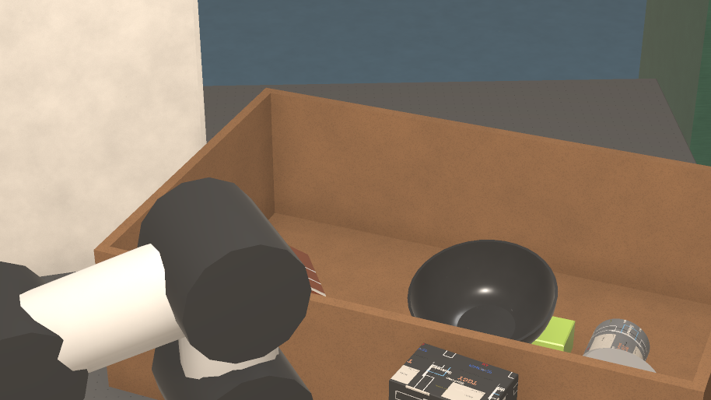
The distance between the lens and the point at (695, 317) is 1.62 metres.
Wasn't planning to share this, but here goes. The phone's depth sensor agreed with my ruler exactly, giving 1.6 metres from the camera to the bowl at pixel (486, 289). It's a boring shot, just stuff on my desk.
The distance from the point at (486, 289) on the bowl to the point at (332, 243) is 0.26 metres.
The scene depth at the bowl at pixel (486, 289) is 1.6 metres.
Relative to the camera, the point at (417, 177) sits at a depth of 1.74 metres.
